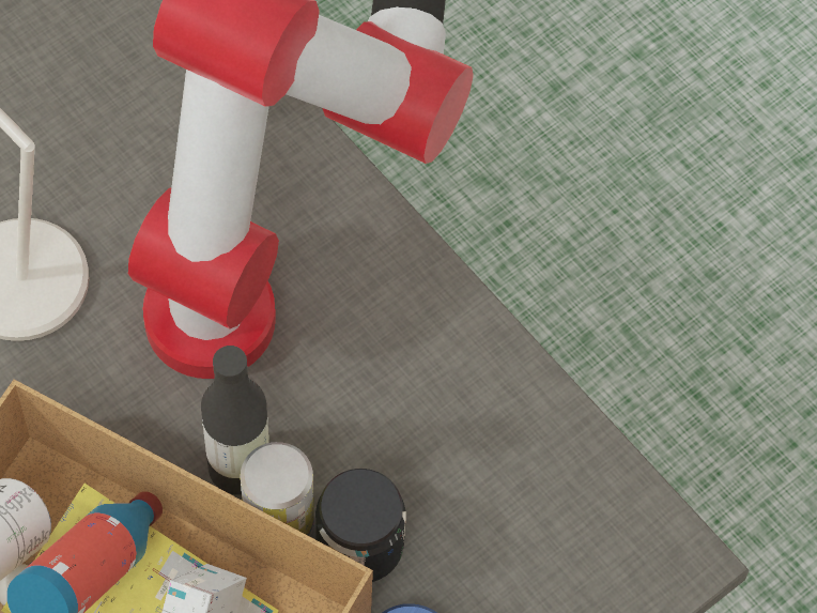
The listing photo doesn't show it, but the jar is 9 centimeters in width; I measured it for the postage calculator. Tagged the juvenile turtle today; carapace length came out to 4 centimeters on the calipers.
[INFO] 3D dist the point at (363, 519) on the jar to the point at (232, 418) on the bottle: 15 centimeters
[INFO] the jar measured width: 9 centimeters
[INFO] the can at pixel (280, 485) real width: 7 centimeters
